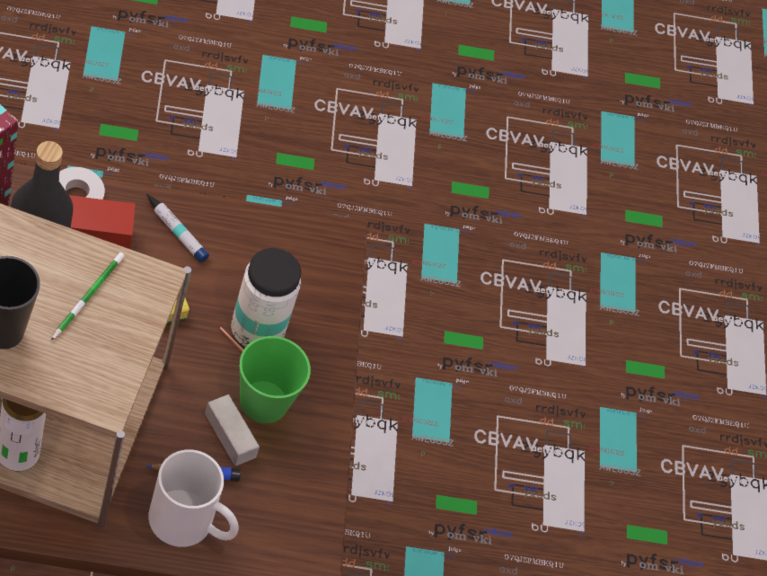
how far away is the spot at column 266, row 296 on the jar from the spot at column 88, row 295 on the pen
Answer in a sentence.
A straight line from the spot at column 88, row 295 on the pen to the spot at column 266, row 296 on the jar would be 0.27 m long.
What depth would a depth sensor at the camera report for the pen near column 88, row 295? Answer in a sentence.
Measured from the camera, the pen near column 88, row 295 is 2.63 m away.
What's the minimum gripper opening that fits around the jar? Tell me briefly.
The width across the jar works out to 0.07 m.
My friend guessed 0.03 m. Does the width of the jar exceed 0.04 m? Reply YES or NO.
YES.
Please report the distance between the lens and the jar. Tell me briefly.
The camera is separated from the jar by 2.79 m.
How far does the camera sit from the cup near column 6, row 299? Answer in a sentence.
In camera coordinates, the cup near column 6, row 299 has a depth of 2.59 m.
